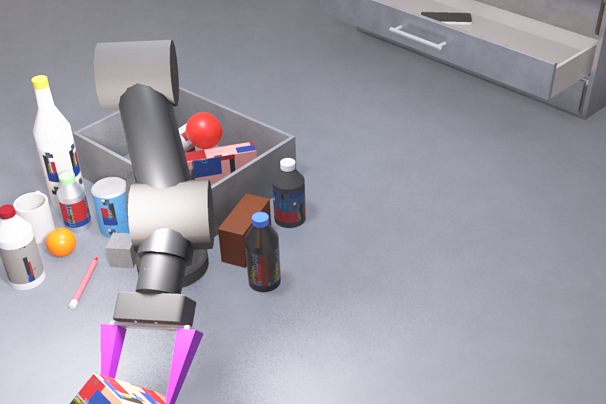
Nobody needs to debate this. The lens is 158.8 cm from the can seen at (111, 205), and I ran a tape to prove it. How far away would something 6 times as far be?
Going by the figure you gave, it's 952.8 cm.
